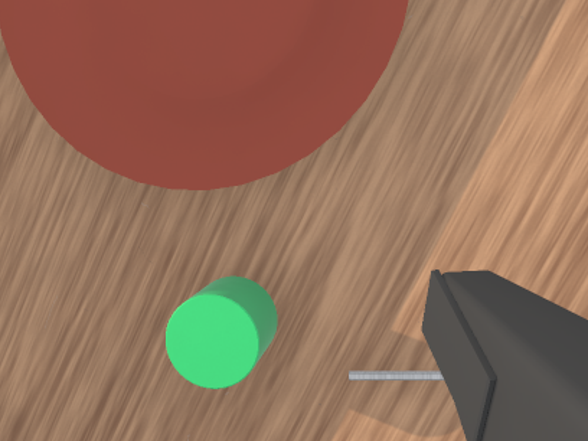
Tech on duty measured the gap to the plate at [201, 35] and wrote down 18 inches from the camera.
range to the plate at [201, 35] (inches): 18
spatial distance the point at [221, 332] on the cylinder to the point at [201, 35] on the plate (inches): 6.4
